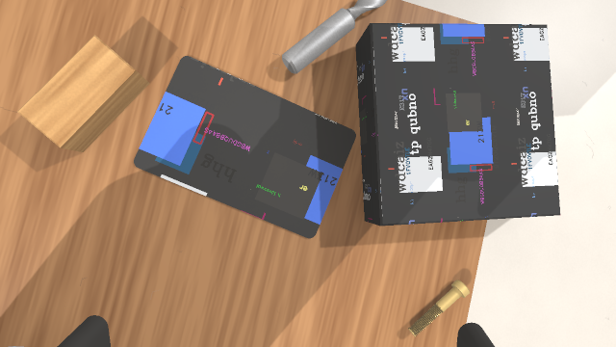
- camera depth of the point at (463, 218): 0.15 meters.
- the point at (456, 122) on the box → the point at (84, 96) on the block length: 0.15 meters.
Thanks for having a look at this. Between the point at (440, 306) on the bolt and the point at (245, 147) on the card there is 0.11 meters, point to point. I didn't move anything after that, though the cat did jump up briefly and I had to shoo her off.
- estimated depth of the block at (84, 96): 0.14 meters.
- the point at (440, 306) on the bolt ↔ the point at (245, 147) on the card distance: 0.11 meters.
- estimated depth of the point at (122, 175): 0.15 meters.
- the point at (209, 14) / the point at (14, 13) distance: 0.08 meters.
